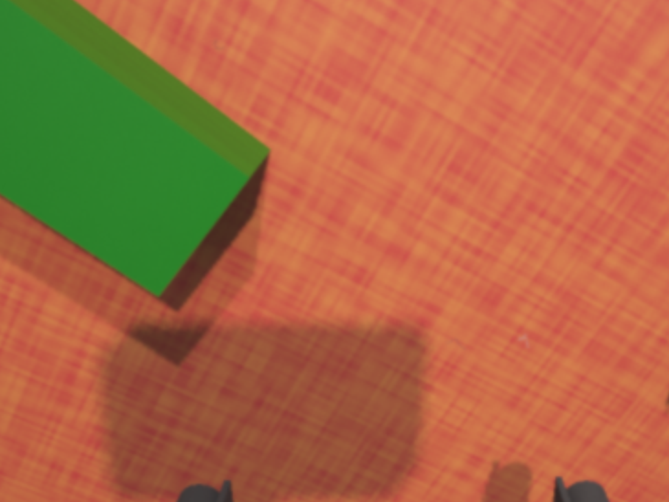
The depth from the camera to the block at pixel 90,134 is 11.8 centimeters.
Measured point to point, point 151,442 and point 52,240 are 5.6 centimeters apart.
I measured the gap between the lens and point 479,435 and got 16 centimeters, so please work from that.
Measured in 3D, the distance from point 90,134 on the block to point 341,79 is 4.8 centimeters.
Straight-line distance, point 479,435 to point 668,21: 10.4 centimeters.
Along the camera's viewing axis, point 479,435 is 16 centimeters out.
